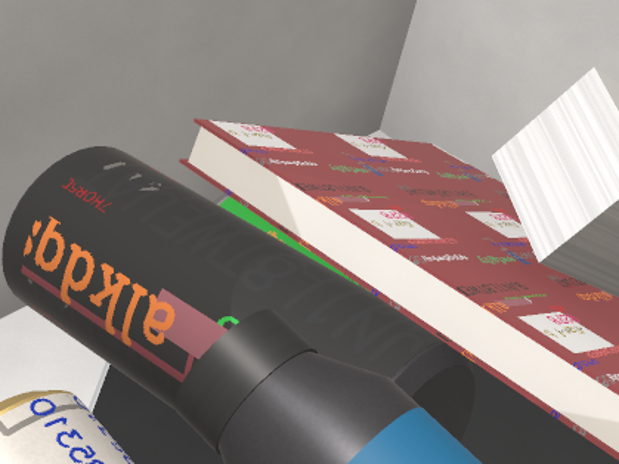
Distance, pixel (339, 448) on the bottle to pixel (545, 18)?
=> Approx. 292 mm
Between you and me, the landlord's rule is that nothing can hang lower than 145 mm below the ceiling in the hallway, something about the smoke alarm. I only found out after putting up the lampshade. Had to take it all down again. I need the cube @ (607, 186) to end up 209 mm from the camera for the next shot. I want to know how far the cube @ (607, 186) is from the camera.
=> Approx. 297 mm
